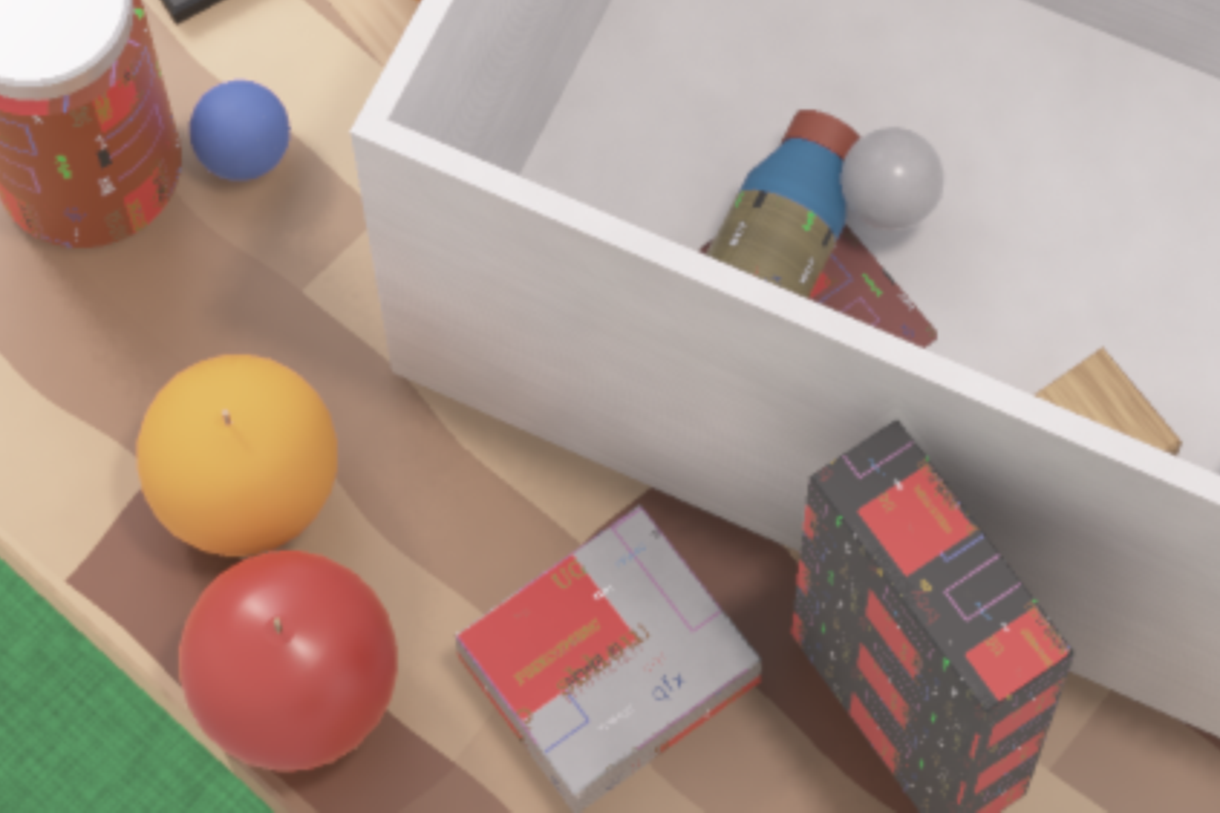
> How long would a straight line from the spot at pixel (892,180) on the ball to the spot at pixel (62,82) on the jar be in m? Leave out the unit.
0.32
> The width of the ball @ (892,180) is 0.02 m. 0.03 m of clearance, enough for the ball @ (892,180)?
yes
